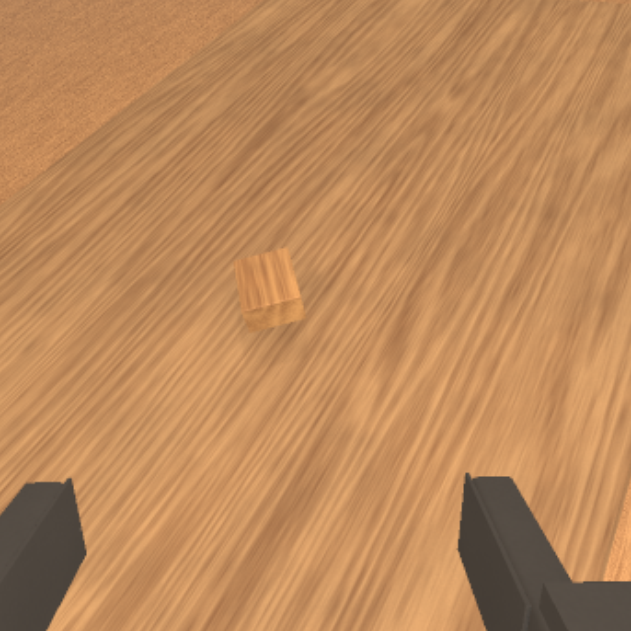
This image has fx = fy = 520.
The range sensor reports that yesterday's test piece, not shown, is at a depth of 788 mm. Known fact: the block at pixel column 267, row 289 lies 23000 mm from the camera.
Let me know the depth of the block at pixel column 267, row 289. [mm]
About 322 mm, going by the photo. Is 23000 mm a typo?

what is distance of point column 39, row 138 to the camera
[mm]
It's roughly 2436 mm from the lens.

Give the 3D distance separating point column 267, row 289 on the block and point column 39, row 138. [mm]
Estimated: 2604 mm.

